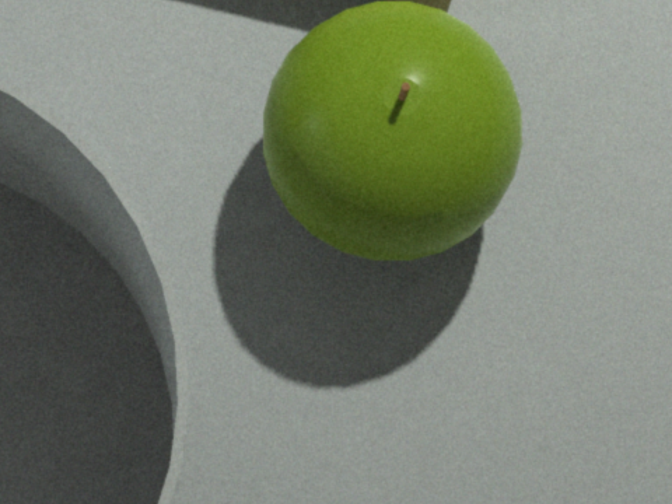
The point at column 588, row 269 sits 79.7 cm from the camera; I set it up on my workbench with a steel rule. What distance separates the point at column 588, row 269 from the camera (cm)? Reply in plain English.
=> In camera coordinates, the point at column 588, row 269 has a depth of 79.7 cm.
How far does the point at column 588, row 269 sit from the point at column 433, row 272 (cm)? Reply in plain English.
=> As the crow flies, the point at column 433, row 272 to the point at column 588, row 269 is 6.1 cm.
